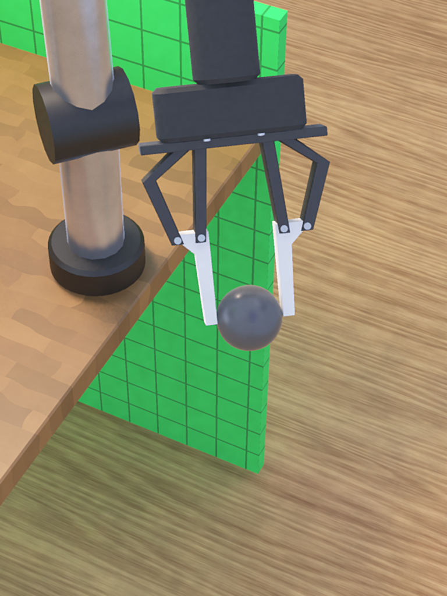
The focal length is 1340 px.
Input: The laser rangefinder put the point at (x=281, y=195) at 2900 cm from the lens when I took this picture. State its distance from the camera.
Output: 2900 cm can't be right. It looks like about 84.5 cm.
